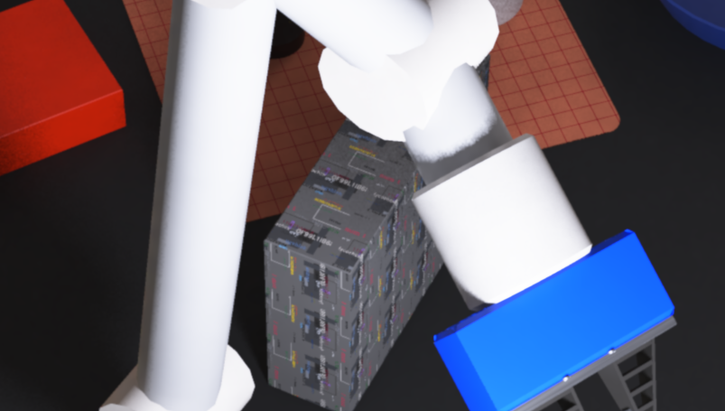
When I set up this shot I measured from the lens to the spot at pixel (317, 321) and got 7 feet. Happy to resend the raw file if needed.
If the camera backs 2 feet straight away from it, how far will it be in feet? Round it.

It works out to 9 feet.

